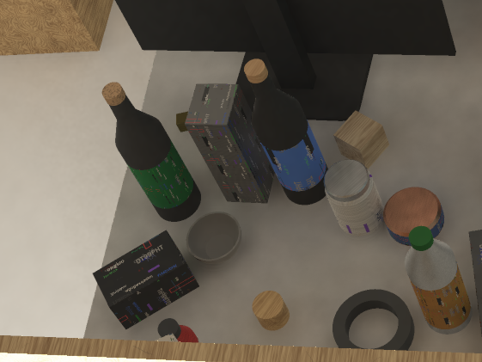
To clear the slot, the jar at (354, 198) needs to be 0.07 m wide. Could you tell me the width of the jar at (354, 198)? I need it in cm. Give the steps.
Depth ≈ 201.5 cm
Edges: (331, 206), (376, 188)
Size in the image = √((376 - 331)² + (206 - 188)²) = 48 px
Focal length ≈ 1400 px
True size = depth · size in the image / focal length = 201.5 · 48 / 1400 = 6.9 cm
